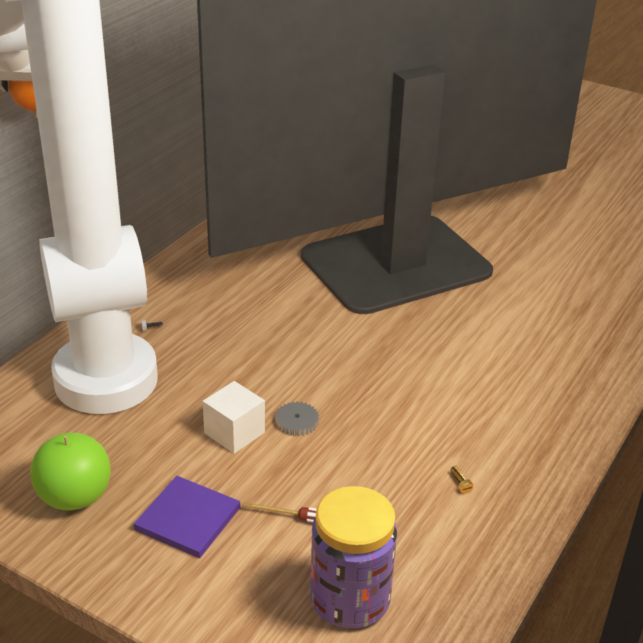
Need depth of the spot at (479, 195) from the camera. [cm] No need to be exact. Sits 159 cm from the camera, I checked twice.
159

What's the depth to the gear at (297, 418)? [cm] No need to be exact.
116

